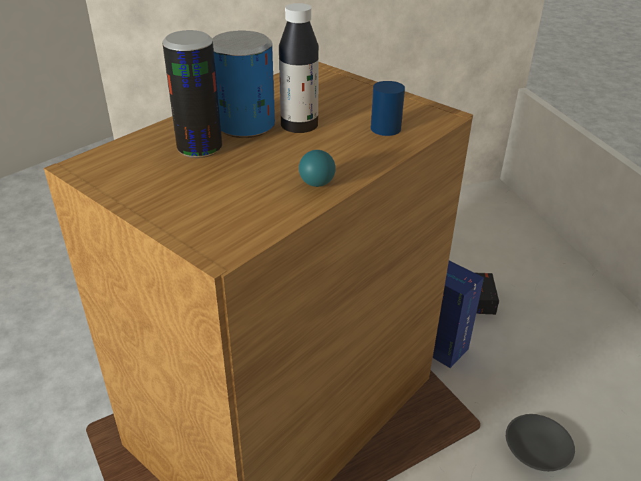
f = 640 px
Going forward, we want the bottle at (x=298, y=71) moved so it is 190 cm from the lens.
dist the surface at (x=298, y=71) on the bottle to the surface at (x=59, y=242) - 232.4 cm
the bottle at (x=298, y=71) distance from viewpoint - 75.2 cm
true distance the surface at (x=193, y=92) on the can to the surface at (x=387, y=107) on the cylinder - 23.3 cm
